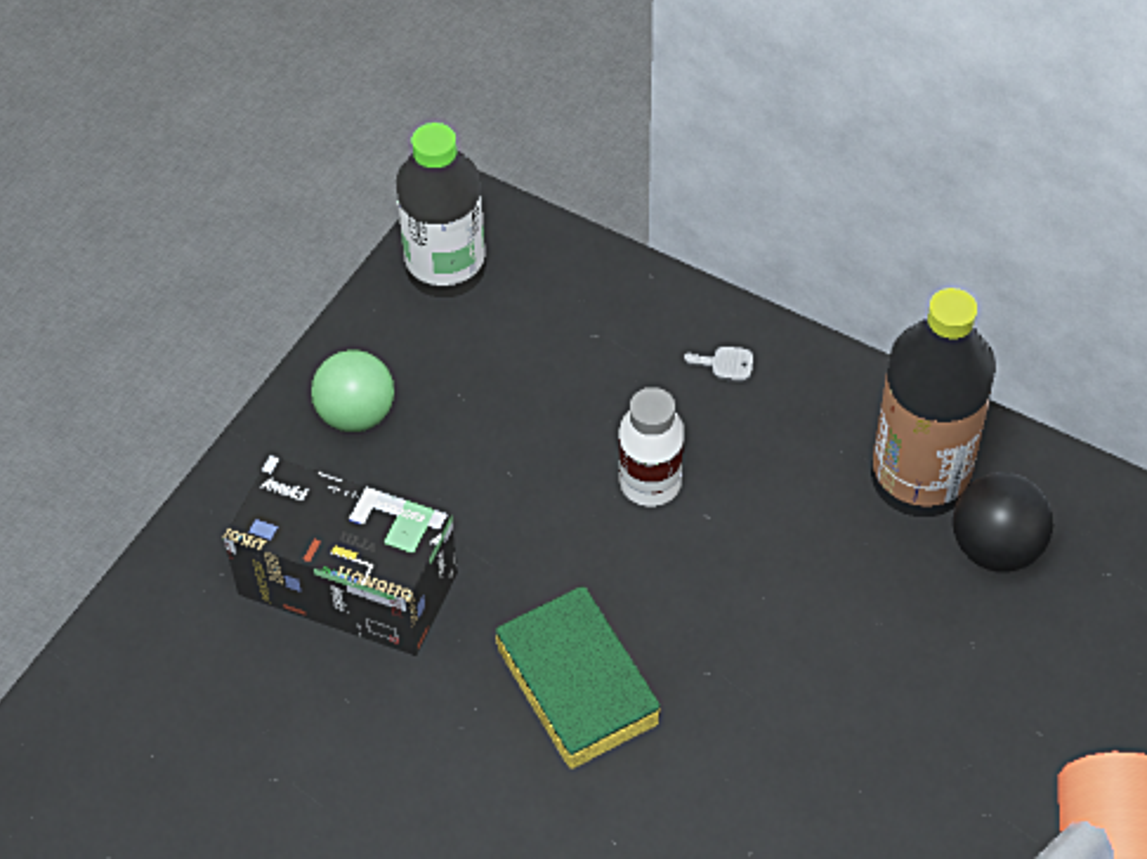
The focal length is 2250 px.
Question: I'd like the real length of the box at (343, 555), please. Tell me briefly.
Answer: Roughly 15 cm.

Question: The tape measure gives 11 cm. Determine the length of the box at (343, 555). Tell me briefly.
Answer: According to the information above, 11 cm.

